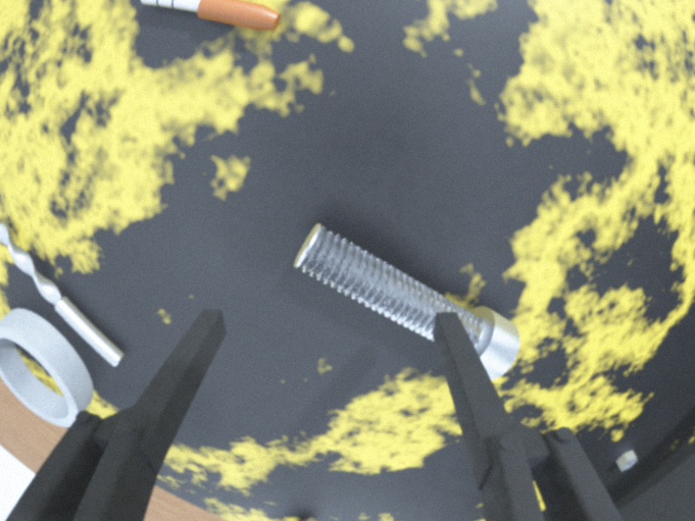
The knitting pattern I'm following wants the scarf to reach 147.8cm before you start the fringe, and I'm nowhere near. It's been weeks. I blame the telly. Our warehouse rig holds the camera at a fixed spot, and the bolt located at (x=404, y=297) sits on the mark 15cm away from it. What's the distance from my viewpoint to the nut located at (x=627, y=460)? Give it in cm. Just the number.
25.4
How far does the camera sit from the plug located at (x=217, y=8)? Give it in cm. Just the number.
11.3
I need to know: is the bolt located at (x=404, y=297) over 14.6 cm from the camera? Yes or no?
Yes.
